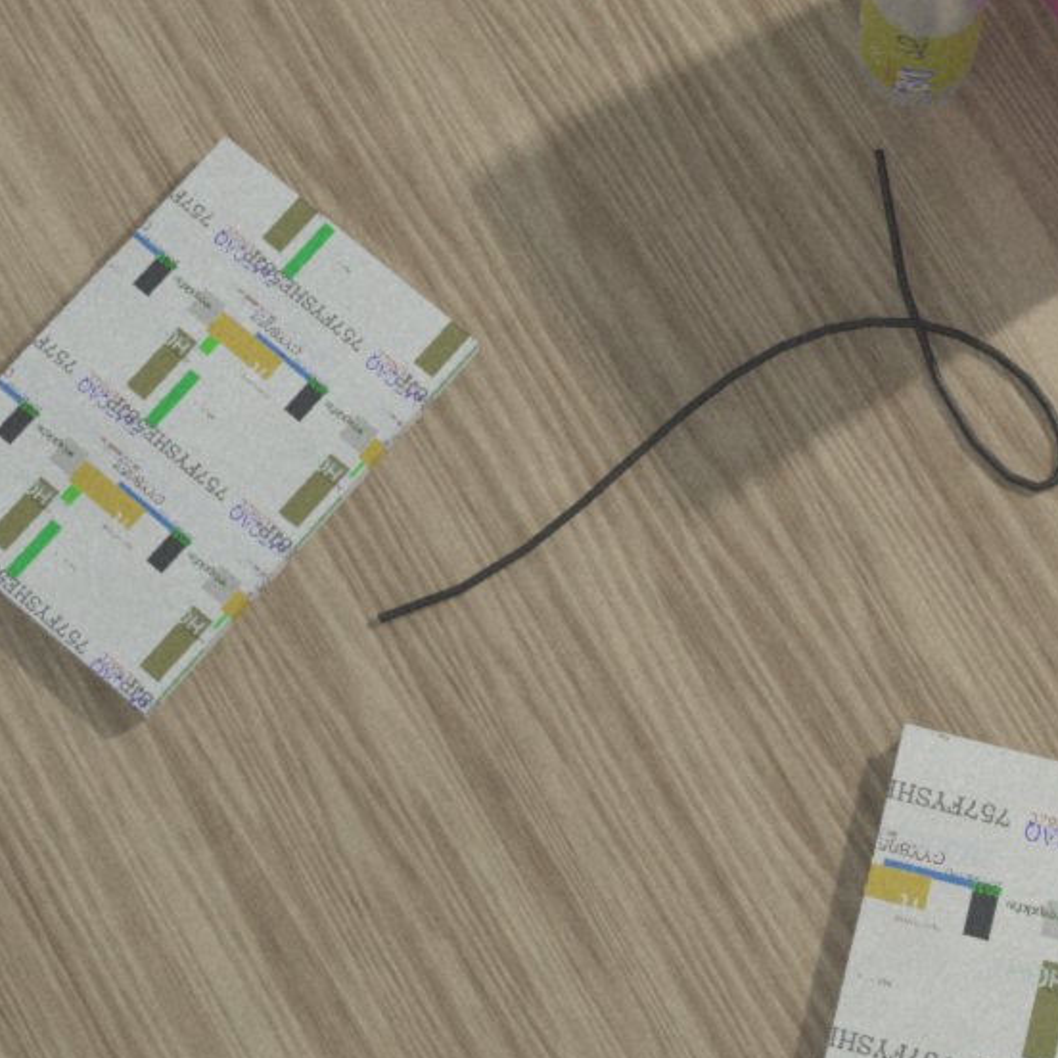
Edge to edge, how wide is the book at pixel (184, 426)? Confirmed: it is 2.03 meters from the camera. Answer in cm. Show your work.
Distance ≈ 203.0 cm (from the question)
Edges: (63, 311), (311, 534)
Span in pixels = √((311 − 63)² + (534 − 311)²) = 334 px
Focal length ≈ 3740 px
True span = distance × span in pixels / focal length = 203.0 × 334 / 3740 = 18.1 cm
